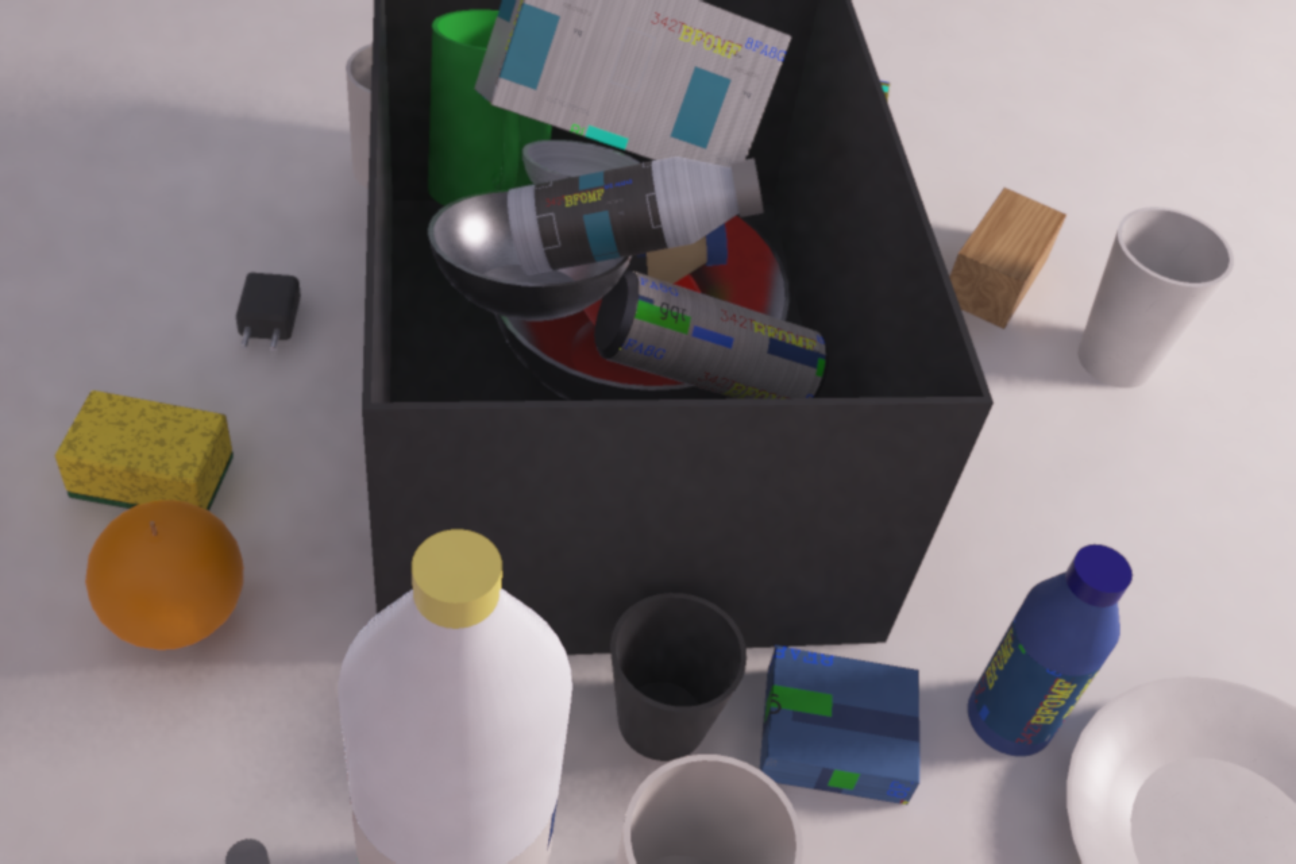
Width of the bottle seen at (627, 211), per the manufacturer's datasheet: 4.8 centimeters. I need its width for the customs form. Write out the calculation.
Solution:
True span = 4.8 cm (given)
Answer: 4.8 cm
